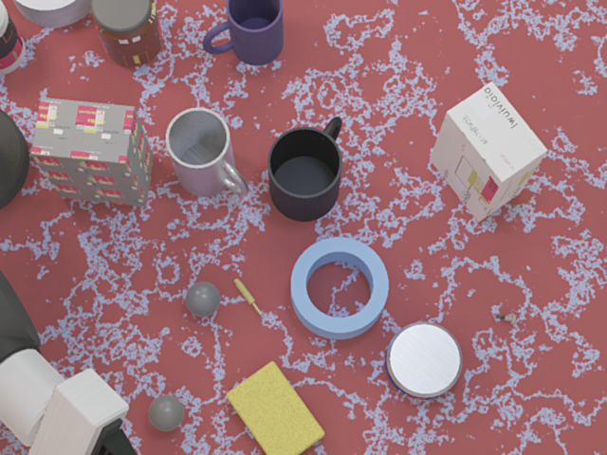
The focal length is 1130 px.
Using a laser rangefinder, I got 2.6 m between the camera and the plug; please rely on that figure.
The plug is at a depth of 2.6 m.
